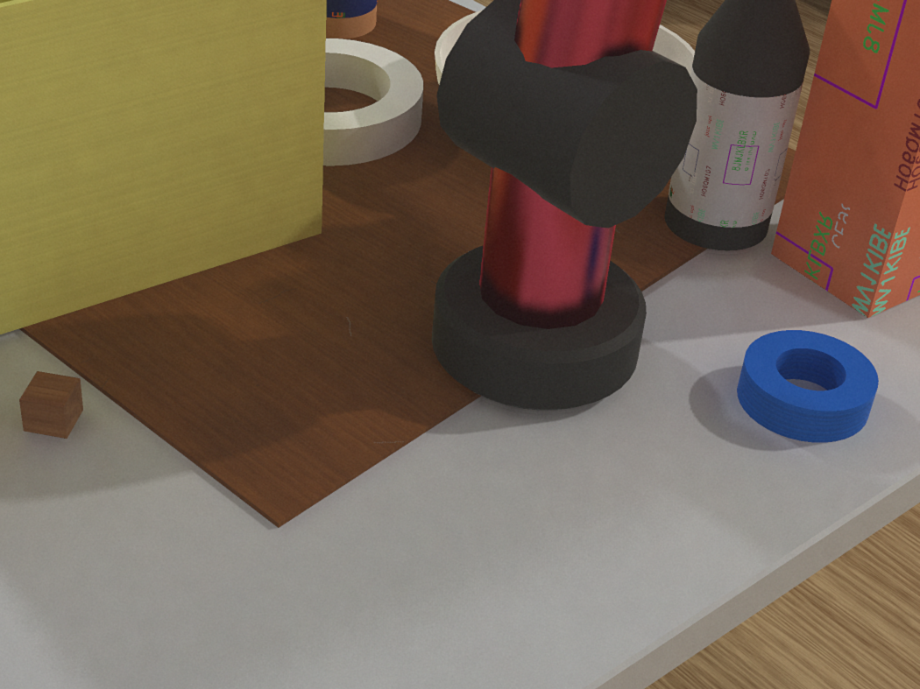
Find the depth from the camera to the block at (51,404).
It's about 68.2 centimetres away.
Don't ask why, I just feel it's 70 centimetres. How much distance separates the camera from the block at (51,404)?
68.2 centimetres.
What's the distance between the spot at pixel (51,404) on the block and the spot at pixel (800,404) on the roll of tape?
Around 33.9 centimetres, point to point.
